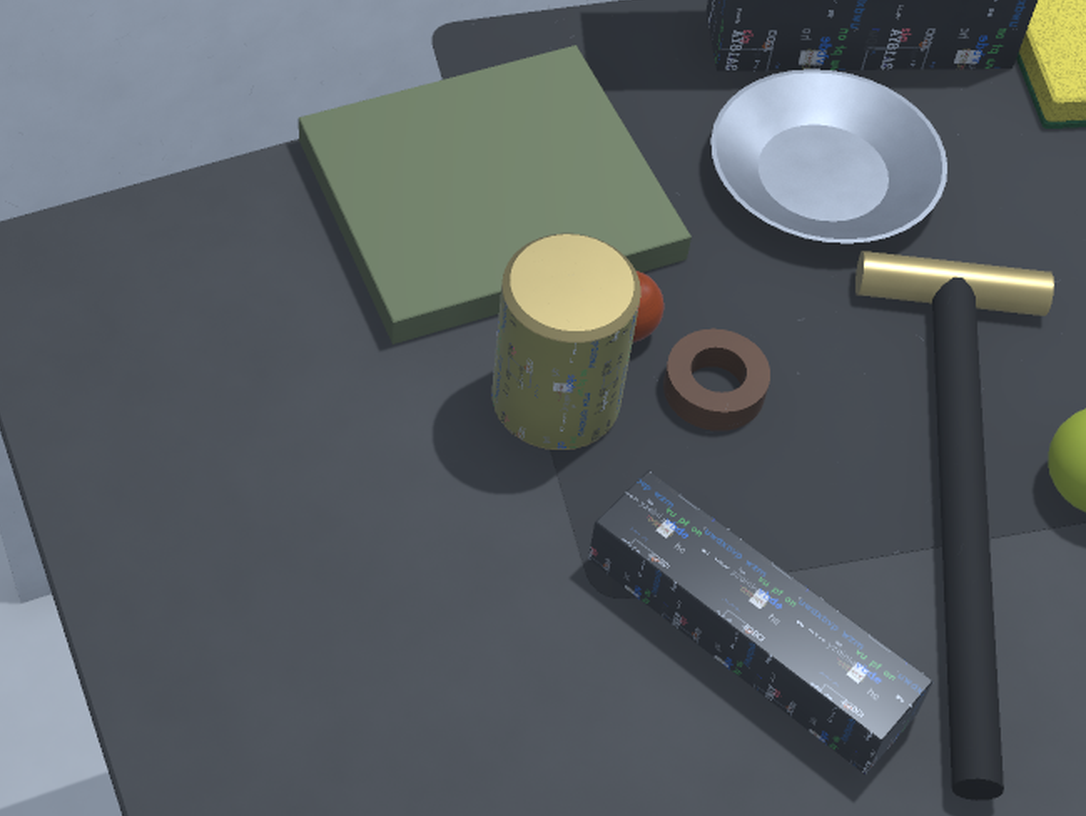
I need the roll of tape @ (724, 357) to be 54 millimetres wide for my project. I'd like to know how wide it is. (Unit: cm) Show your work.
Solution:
Distance from the camera ~ 110.0 cm
Edges: (667, 369), (765, 390)
Span in pixels = sqrt((765 - 667)**2 + (390 - 369)**2) = 100 px
Focal length ~ 1930 px
True span = distance from the camera * span in pixels / focal length = 110.0 * 100 / 1930 = 5.7 cm
